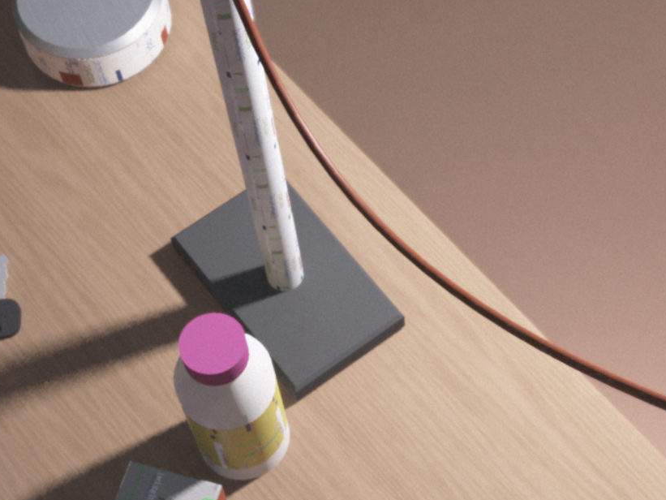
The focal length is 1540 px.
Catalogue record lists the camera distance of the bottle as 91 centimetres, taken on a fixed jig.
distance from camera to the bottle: 91 centimetres
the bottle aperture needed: 5.8 centimetres
